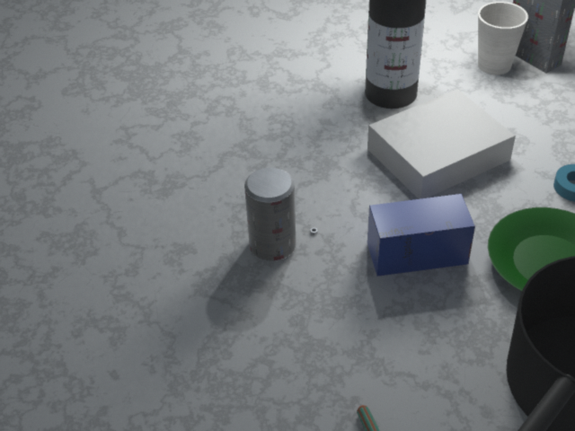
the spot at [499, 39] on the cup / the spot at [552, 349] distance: 58 cm
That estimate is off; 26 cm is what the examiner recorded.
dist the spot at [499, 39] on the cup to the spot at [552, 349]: 26 cm
